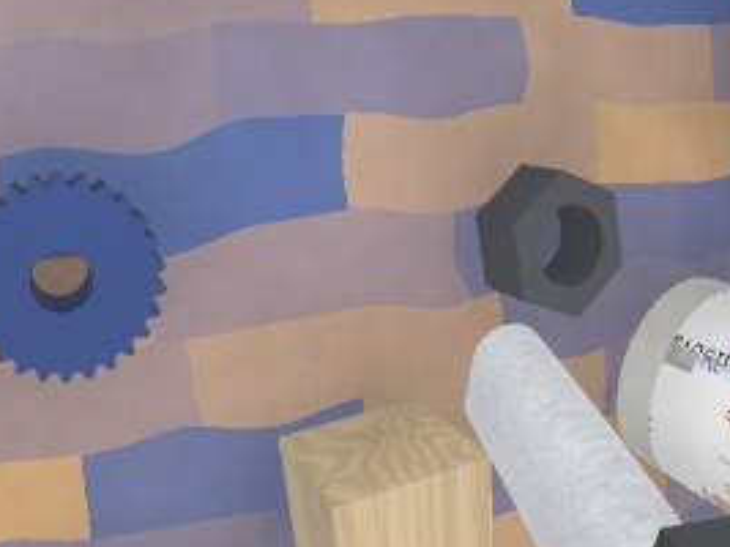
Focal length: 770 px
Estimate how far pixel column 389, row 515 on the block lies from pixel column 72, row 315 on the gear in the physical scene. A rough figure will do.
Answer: ~8 cm
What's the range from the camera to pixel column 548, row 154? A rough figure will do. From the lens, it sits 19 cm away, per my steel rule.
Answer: 19 cm
